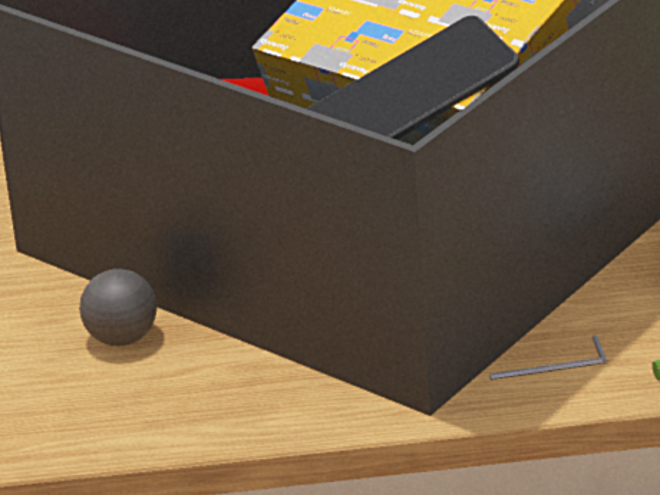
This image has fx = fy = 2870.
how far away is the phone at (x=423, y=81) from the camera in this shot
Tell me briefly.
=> It's 2.09 meters away.
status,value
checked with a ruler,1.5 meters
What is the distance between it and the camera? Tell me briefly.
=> 1.5 meters.
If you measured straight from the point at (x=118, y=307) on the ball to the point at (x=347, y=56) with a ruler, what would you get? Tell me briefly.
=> It comes to 0.18 meters.
